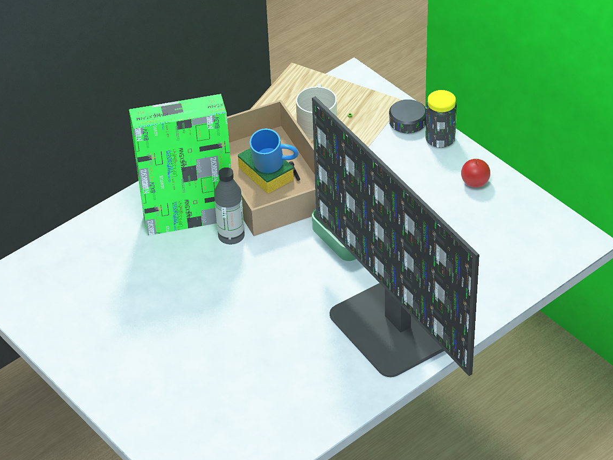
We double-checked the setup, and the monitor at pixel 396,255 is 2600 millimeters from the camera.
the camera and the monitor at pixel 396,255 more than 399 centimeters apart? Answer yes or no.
No
